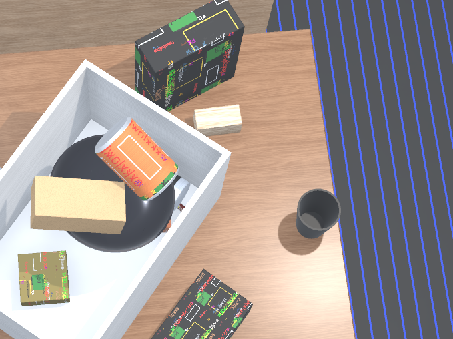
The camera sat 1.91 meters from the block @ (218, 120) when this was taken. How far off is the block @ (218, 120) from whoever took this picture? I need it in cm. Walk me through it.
Distance = 191.0 cm (from the question)
There's nothing to calculate: the depth is 191.0 cm.
